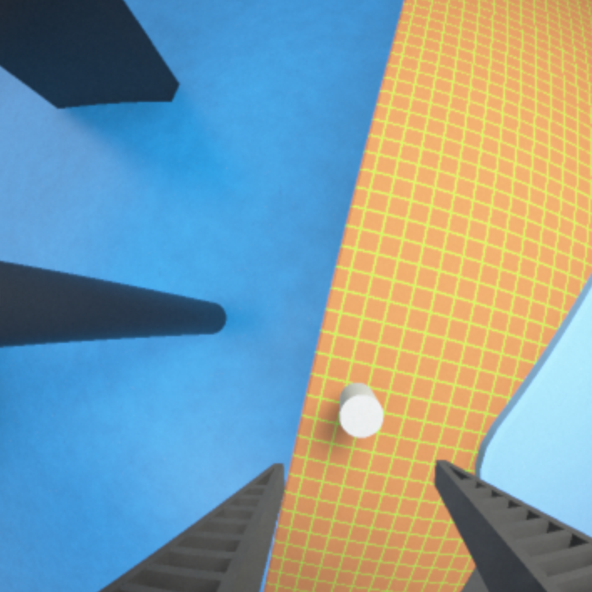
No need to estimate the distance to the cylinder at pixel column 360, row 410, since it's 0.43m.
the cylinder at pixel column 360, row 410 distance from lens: 0.43m
